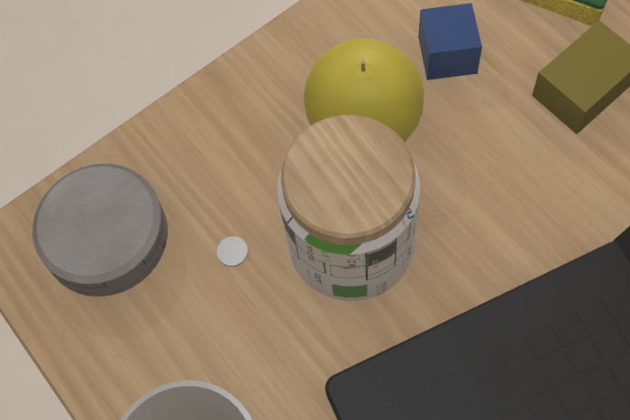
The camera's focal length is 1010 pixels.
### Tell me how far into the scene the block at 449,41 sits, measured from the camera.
722 mm.

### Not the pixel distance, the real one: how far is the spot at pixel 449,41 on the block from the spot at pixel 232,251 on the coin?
212 mm.

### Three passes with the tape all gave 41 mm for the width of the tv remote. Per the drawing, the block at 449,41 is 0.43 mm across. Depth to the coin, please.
687 mm.

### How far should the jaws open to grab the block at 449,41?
0.43 mm can't be right. It looks like about 43 mm.

